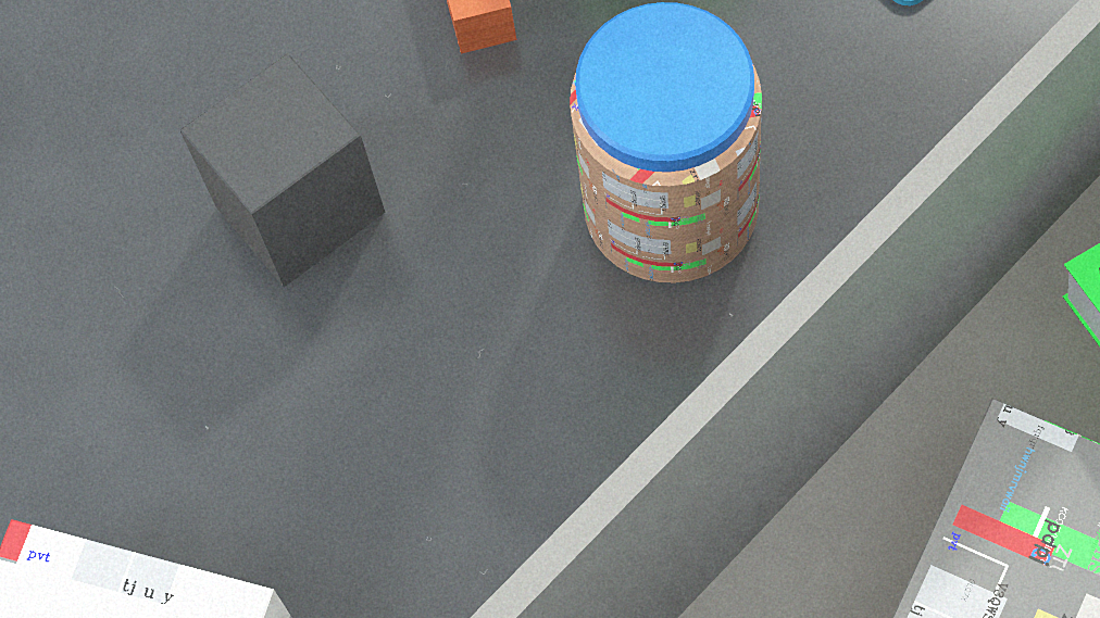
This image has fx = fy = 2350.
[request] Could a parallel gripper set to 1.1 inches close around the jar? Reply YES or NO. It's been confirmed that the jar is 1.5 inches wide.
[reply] NO
